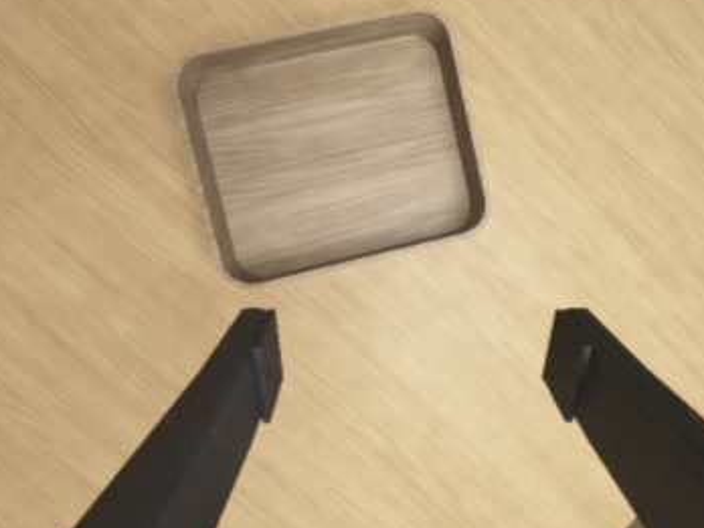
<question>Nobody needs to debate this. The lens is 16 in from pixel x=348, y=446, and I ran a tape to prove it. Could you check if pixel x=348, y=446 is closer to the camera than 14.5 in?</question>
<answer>No.</answer>
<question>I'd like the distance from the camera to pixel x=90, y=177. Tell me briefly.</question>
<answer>14.6 in from the camera.</answer>
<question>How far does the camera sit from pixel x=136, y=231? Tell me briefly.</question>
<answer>That's 14.9 in.</answer>
